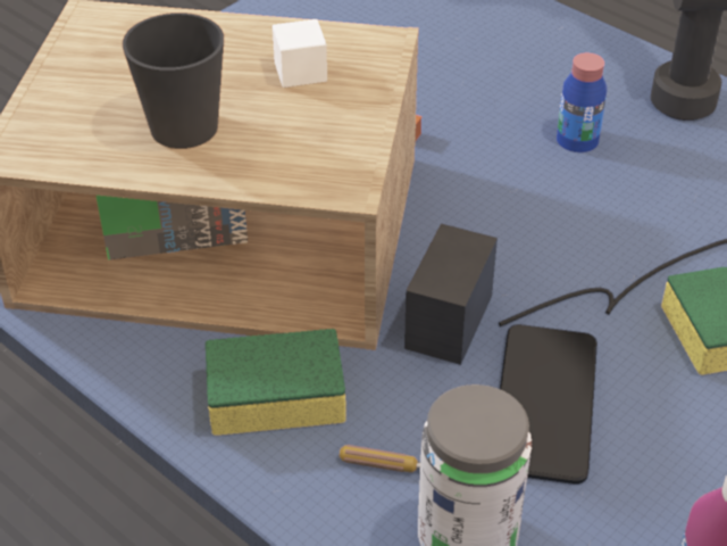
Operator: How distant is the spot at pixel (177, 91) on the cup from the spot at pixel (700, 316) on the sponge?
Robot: They're about 47 cm apart.
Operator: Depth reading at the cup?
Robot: The cup sits about 100.4 cm away.
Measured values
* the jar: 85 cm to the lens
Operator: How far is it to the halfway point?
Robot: That would be 42.5 cm.
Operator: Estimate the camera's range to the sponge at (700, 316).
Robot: 107.3 cm from the camera.
